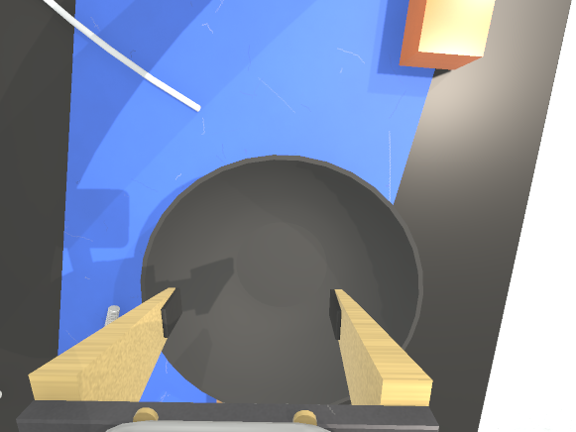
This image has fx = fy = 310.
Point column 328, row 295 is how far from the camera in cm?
27.2

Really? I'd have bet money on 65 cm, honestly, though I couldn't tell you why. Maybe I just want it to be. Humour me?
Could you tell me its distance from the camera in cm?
27.2

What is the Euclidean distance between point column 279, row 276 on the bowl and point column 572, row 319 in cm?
132.8

